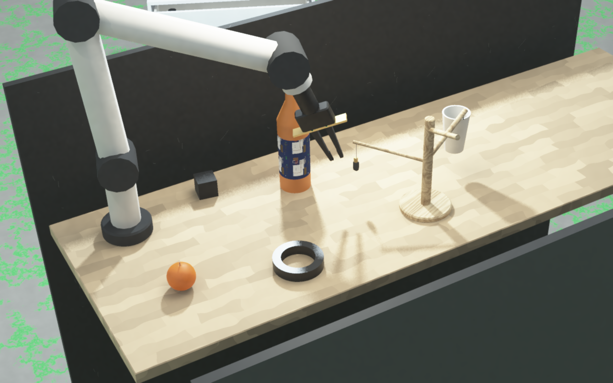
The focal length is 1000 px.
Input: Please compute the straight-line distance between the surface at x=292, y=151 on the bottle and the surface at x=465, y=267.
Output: approximately 1.23m
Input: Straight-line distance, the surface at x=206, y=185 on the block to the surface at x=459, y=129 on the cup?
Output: approximately 0.61m
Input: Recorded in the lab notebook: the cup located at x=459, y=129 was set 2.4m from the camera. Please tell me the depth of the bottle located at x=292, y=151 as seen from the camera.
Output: approximately 2.39m
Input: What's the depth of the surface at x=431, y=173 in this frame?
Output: approximately 2.33m
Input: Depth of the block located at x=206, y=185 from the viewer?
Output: approximately 2.43m
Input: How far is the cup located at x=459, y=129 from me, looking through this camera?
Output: 2.4m
